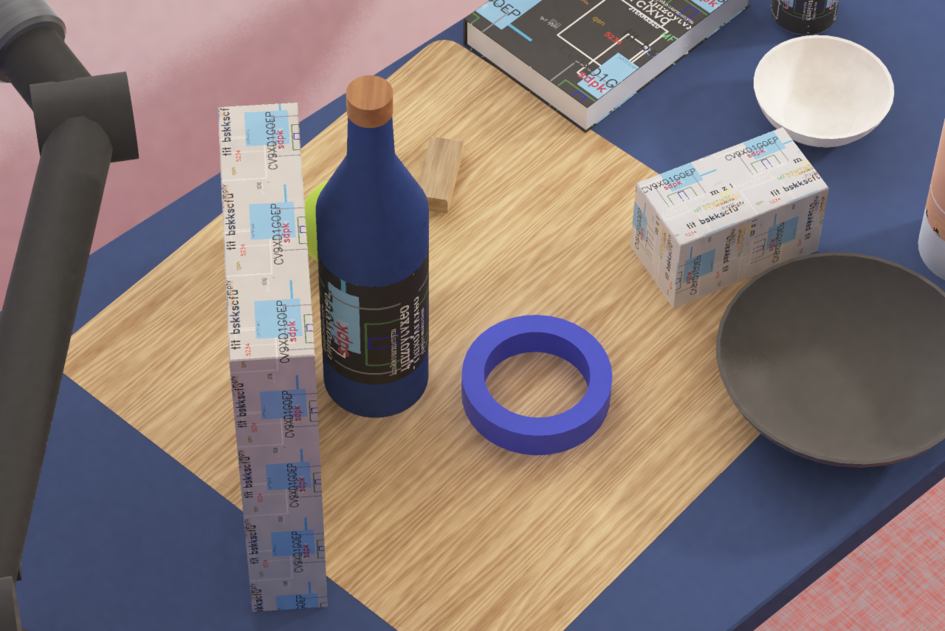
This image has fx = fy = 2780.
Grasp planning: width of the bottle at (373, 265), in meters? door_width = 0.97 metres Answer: 0.07
